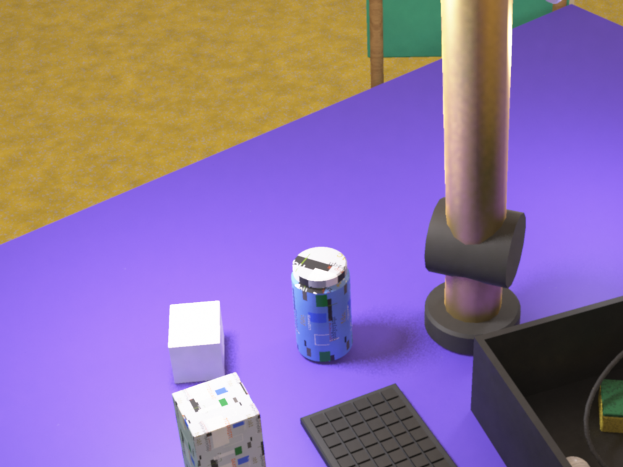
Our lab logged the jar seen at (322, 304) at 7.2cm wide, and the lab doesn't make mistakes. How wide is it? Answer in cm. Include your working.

Real size ≈ 7.2 cm (from the question)
Answer: 7.2 cm
